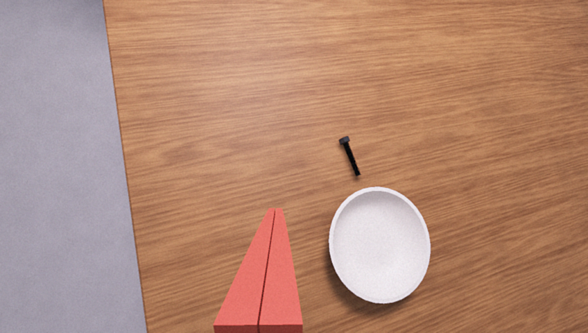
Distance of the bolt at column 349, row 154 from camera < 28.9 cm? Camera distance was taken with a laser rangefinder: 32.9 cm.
No
